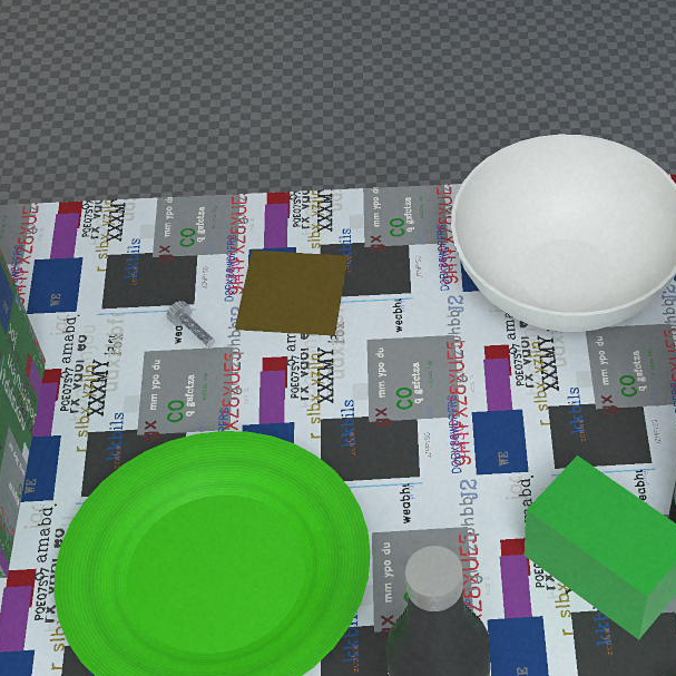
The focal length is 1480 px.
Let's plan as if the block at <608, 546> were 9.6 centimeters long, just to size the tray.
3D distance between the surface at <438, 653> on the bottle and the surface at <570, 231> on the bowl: 48.7 centimeters
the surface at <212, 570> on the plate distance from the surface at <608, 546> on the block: 27.8 centimeters
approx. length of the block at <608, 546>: 11.5 centimeters
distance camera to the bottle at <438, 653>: 81.7 centimeters
